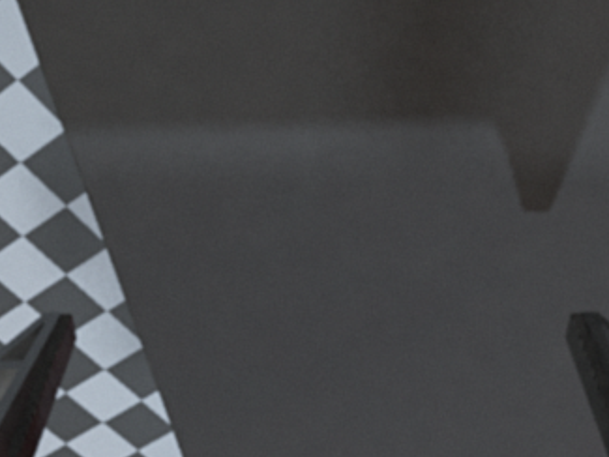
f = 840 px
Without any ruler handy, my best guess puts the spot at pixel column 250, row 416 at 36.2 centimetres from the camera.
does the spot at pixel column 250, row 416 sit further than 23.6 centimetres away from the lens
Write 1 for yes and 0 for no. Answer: 0
